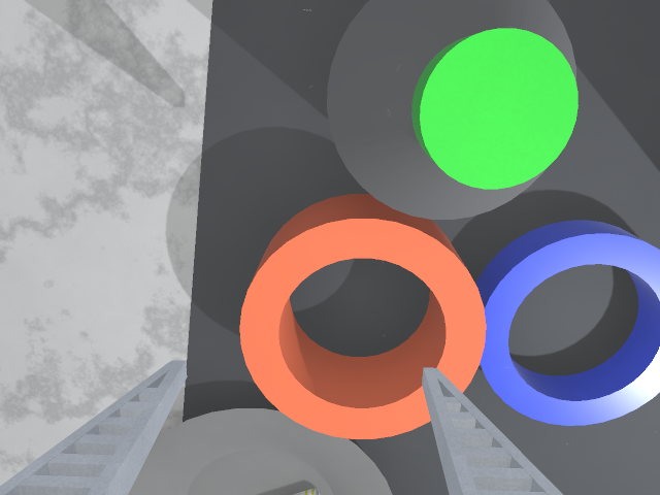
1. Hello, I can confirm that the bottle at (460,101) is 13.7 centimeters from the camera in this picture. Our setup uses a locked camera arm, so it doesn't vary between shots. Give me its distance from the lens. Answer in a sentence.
In camera coordinates, the bottle at (460,101) has a depth of 13.7 centimeters.
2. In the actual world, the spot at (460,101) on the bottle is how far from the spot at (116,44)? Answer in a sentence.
A string stretched from the spot at (460,101) on the bottle to the spot at (116,44) would measure 28.1 centimeters.
